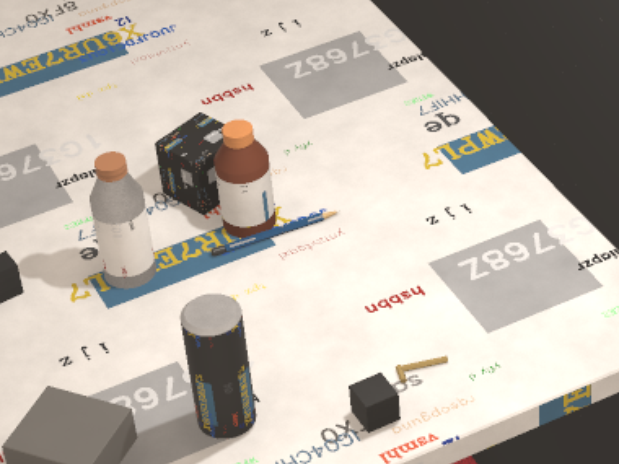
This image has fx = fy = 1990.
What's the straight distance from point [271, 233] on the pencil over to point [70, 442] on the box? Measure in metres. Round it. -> About 0.3 metres, straight-line.
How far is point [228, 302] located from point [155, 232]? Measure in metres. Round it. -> Looks like 0.3 metres.
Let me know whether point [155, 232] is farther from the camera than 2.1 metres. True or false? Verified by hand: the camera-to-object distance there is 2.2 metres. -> true
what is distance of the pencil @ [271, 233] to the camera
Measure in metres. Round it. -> Depth: 2.2 metres.
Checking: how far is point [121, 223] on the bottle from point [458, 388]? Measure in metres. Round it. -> It comes to 0.4 metres.
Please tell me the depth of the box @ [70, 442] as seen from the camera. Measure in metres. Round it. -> The depth is 1.9 metres.
